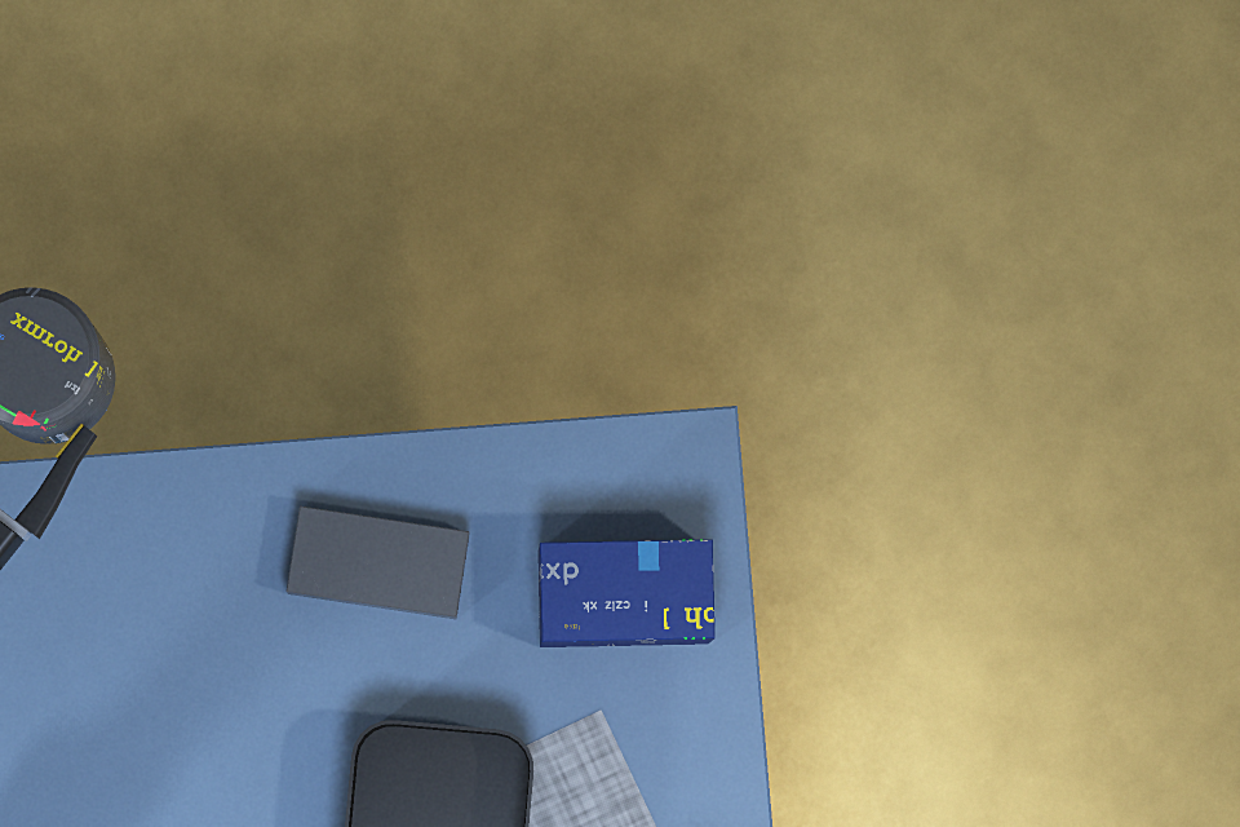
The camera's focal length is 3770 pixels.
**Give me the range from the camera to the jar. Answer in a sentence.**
The camera depth at the jar is 2.22 m.

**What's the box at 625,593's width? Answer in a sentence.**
The span of the box at 625,593 from edge to edge is 0.07 m.

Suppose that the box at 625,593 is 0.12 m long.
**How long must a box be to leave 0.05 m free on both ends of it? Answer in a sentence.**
That comes to 0.22 m.

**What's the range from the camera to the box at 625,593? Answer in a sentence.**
In camera coordinates, the box at 625,593 has a depth of 2.59 m.

